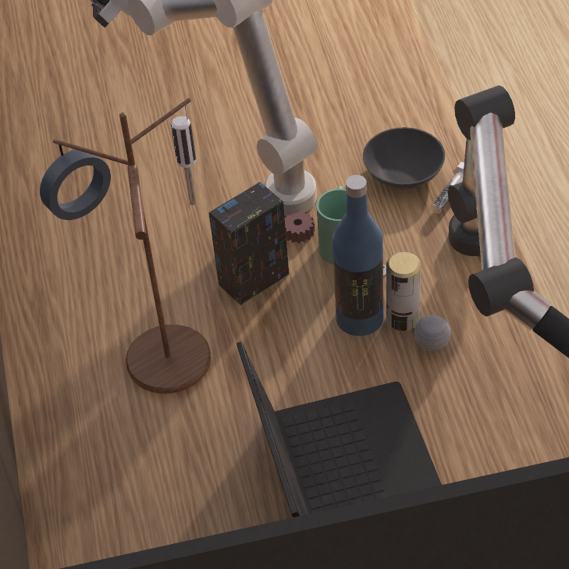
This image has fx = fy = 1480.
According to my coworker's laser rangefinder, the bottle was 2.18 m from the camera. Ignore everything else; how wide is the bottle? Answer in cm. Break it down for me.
Depth = 218.0 cm (your figure)
Edge pixels: (333, 255), (382, 255)
Span in pixels = 382 - 333 = 49 px
Physical span = depth × span in pixels / focal length = 218.0 × 49 / 1480 = 7.2 cm
